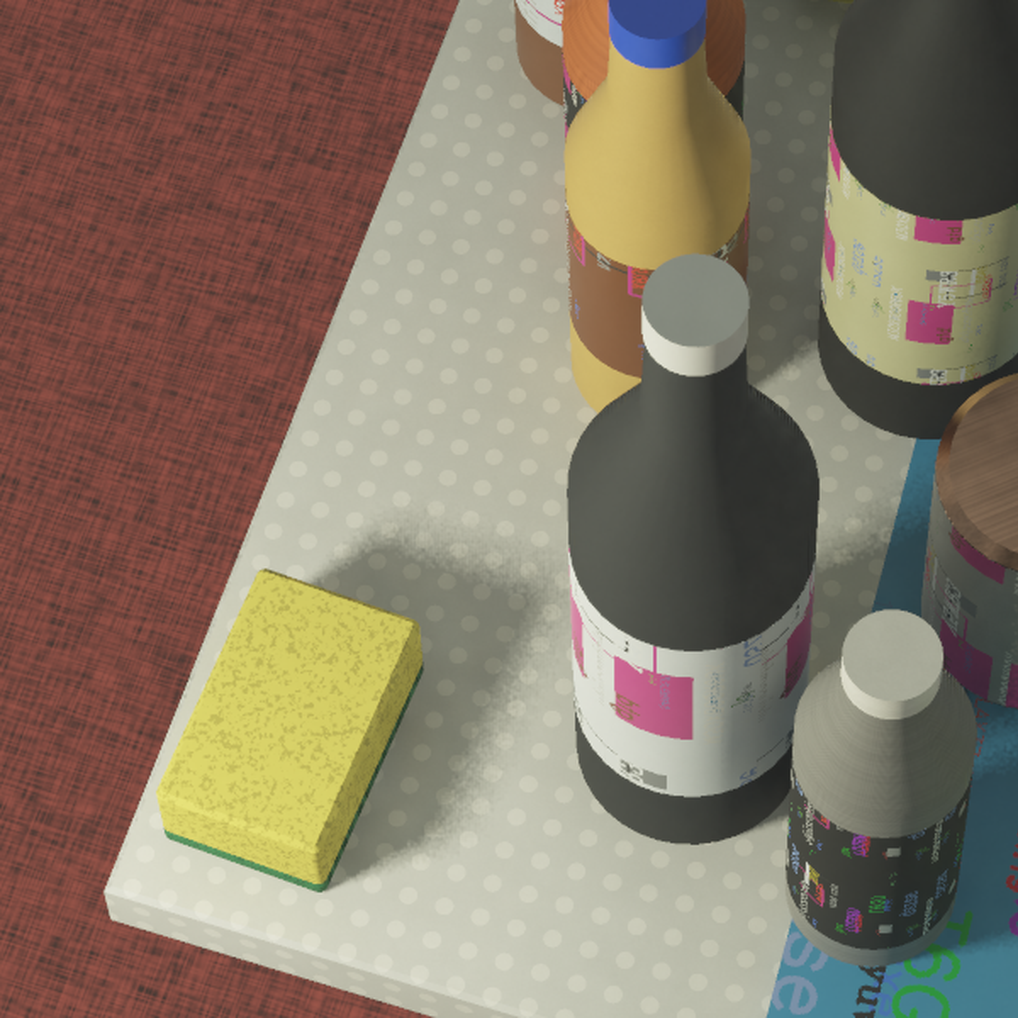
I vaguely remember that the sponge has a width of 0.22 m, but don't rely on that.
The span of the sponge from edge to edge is 0.06 m.
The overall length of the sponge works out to 0.09 m.
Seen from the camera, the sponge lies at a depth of 1.67 m.
